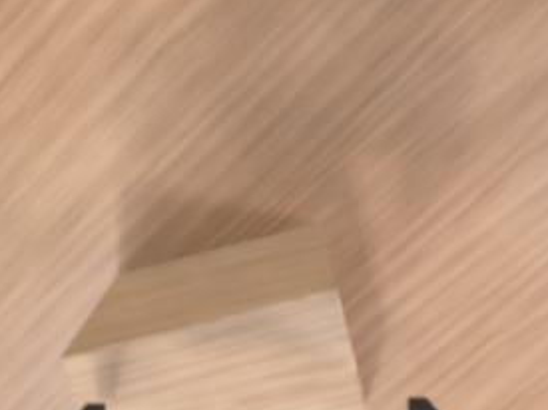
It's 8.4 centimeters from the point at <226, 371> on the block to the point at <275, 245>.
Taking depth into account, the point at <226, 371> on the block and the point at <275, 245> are 8.4 centimeters apart.
